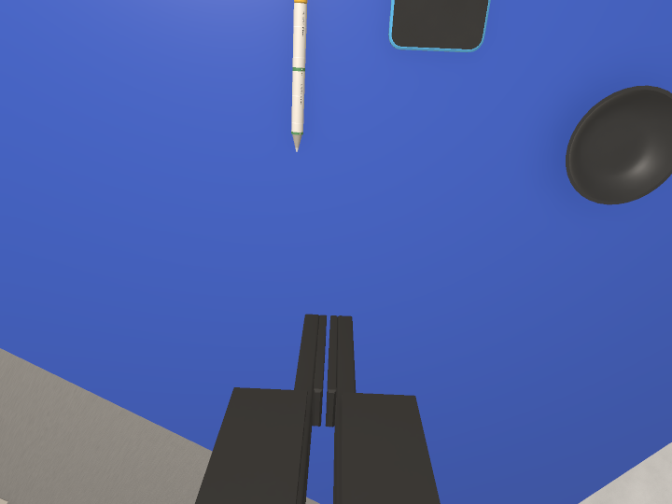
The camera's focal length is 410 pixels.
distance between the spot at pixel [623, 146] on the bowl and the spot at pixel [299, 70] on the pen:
288mm
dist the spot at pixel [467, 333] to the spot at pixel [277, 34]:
350mm
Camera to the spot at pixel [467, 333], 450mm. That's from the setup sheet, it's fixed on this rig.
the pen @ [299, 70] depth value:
336mm
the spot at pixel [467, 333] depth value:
450mm
